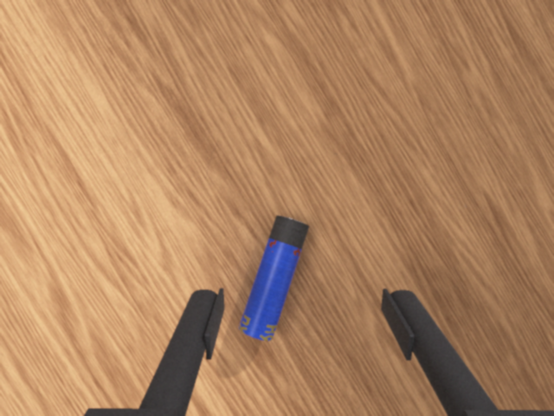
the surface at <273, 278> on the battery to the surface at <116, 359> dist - 10.3 centimetres
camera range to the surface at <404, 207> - 23.4 centimetres
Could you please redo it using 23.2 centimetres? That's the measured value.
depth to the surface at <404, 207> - 23.2 centimetres
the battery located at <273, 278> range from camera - 19.6 centimetres
